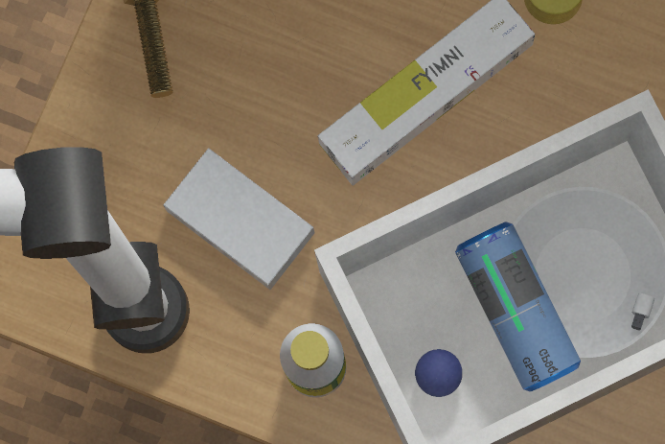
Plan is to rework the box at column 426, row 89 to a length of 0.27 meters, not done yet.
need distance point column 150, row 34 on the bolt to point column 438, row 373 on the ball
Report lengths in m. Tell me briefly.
It comes to 0.38 meters.
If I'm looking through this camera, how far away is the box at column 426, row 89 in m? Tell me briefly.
It's 1.9 meters away.
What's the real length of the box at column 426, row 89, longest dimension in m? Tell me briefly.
I'd say 0.2 meters.
